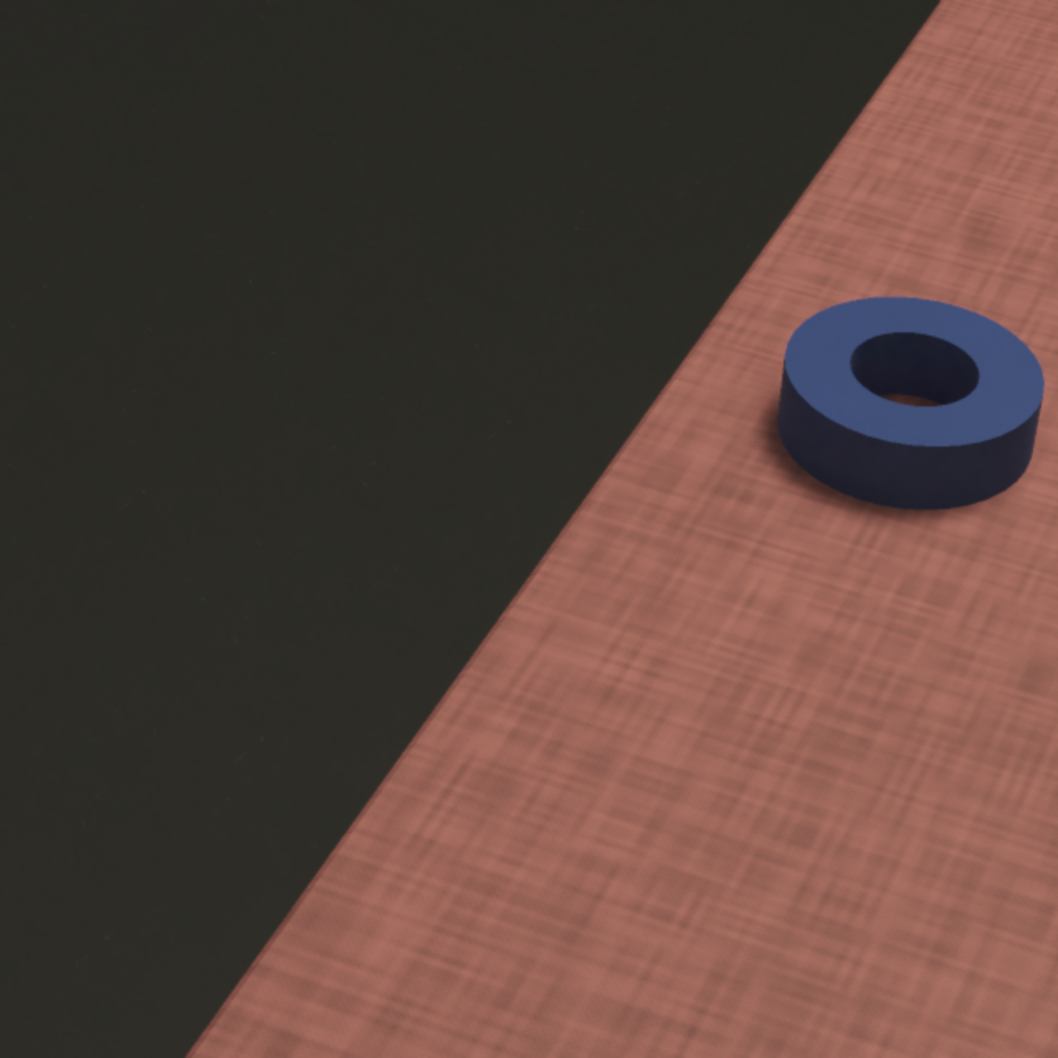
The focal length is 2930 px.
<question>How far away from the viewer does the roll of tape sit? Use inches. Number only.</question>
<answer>27.3</answer>
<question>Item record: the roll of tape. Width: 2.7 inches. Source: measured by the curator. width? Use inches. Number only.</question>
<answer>2.7</answer>
